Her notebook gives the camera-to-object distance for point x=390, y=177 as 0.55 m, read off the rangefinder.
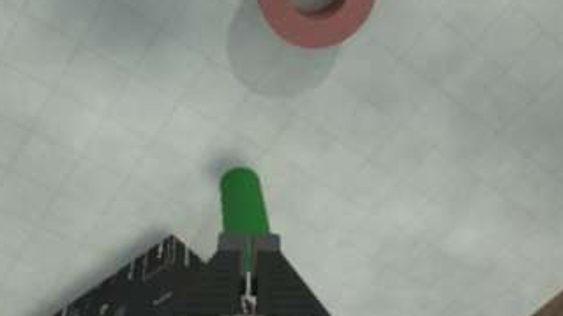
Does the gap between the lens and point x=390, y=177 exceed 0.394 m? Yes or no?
yes

